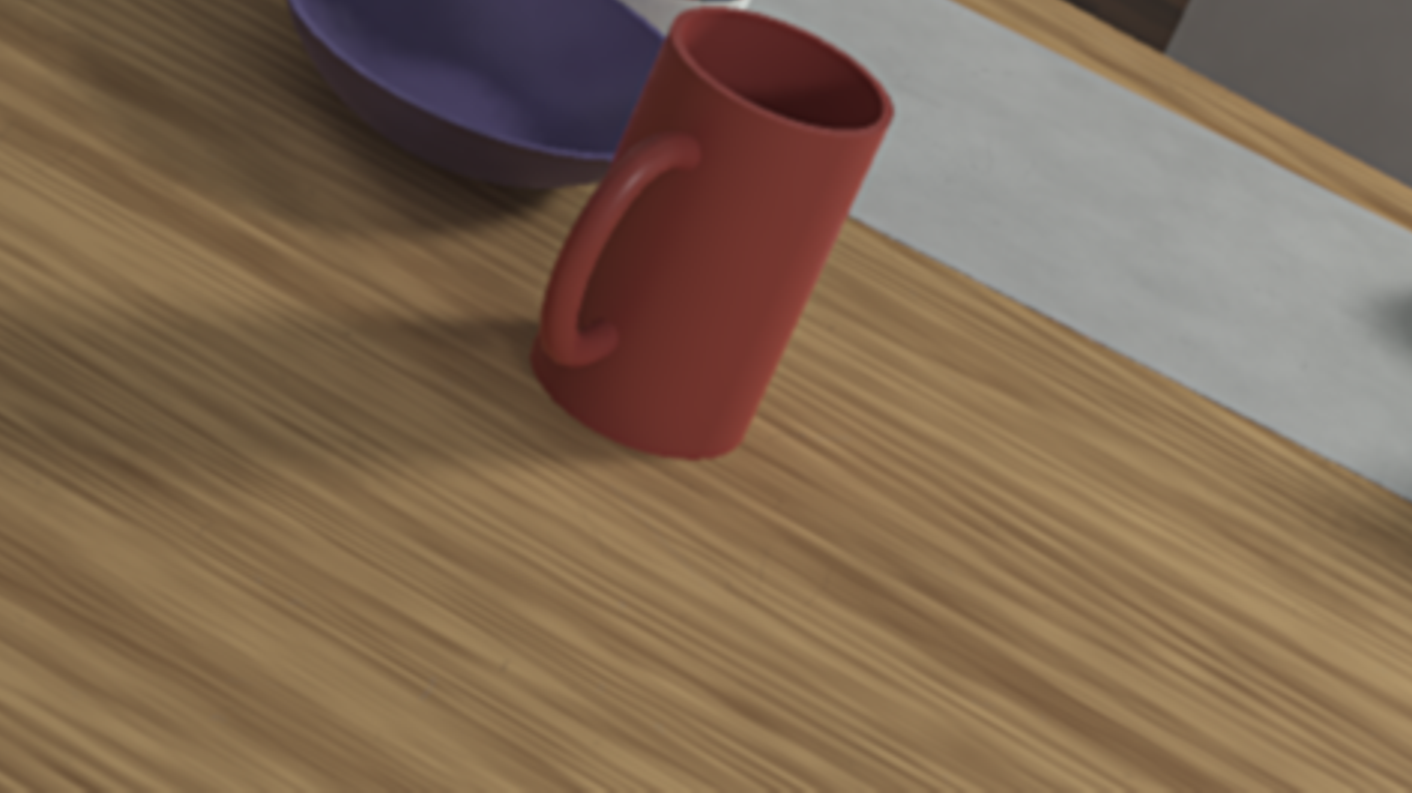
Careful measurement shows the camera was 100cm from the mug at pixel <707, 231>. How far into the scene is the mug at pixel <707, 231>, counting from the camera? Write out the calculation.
Depth = 100.0 cm (given)
So the depth is 100.0 cm.
